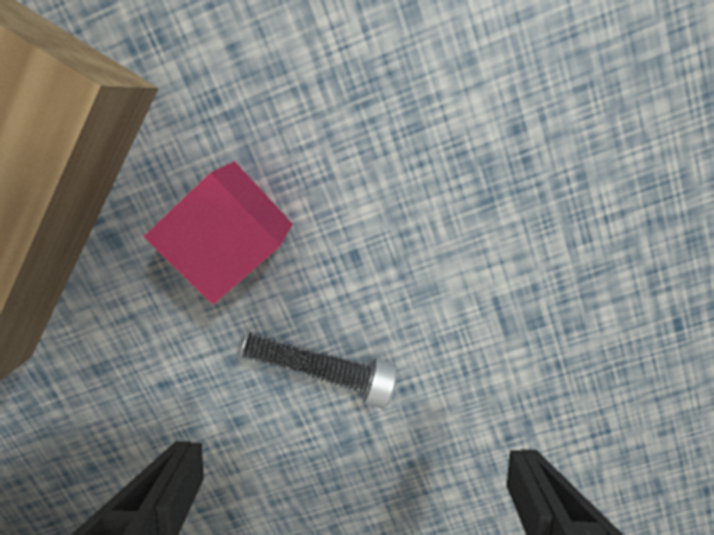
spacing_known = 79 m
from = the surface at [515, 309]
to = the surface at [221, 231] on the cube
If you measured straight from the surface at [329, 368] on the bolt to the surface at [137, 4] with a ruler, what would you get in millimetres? Approximately 98 mm
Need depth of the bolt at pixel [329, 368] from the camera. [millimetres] Approximately 138 mm
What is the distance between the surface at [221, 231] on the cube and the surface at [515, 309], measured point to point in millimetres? That 79 m doesn't fit this picture. I'd estimate 79 mm.
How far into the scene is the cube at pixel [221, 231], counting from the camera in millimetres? Approximately 114 mm
